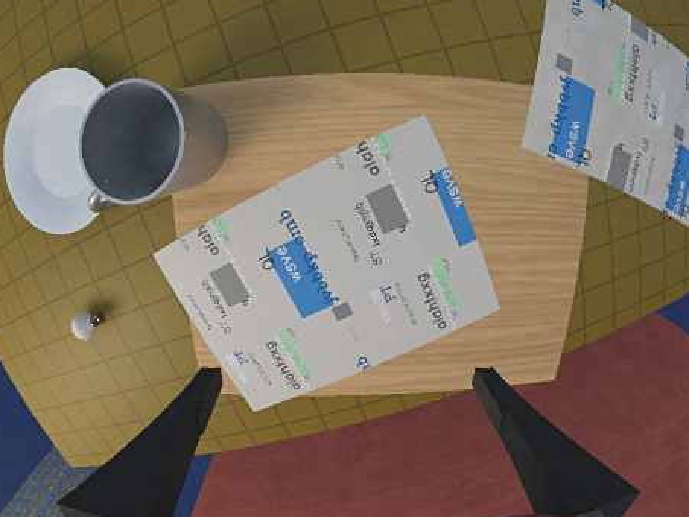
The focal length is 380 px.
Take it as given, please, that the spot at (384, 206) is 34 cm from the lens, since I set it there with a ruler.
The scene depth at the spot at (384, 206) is 34 cm.
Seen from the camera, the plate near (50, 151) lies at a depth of 31.1 cm.
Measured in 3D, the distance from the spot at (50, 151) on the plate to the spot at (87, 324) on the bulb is 19.4 cm.
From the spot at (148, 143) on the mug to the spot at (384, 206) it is 22.9 cm.
